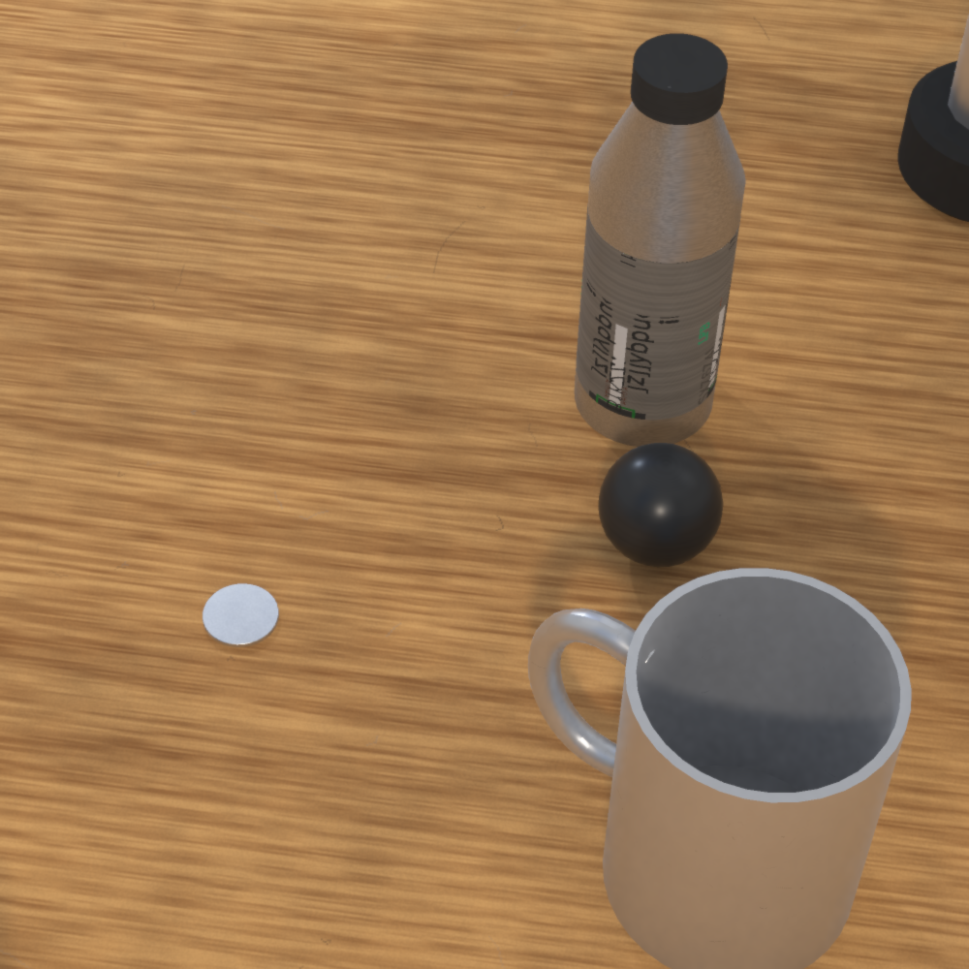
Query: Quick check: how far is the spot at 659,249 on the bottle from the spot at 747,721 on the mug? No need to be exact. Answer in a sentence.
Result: Taking depth into account, the spot at 659,249 on the bottle and the spot at 747,721 on the mug are 16 centimetres apart.
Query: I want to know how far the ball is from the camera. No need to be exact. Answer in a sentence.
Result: The range from the camera to the ball is 70 centimetres.
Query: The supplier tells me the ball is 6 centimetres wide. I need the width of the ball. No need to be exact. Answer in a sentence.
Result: The ball measures 6 centimetres across.
